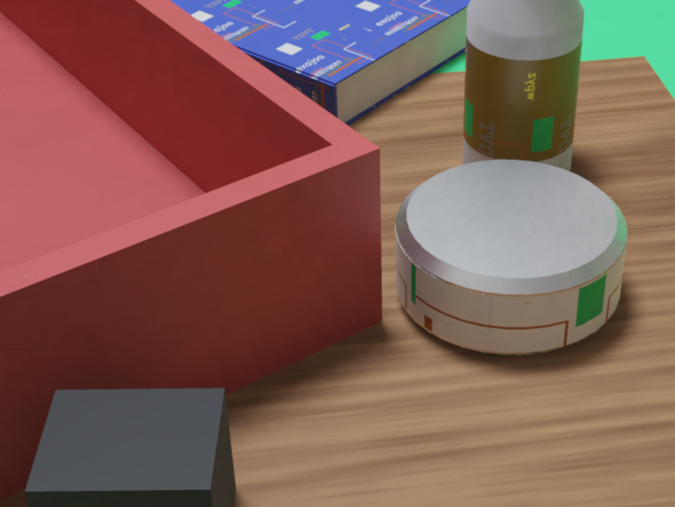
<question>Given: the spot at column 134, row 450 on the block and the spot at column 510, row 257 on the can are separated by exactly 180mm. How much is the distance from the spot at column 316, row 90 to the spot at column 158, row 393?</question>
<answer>275mm</answer>
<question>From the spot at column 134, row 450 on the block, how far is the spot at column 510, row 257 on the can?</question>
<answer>180mm</answer>
